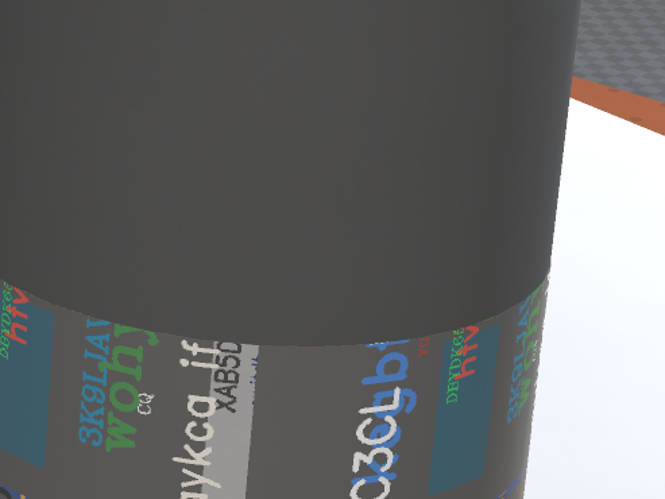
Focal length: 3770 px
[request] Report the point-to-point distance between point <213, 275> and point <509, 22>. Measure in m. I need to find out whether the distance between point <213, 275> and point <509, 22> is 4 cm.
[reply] 0.045 m.
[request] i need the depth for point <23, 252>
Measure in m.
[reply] 0.444 m.
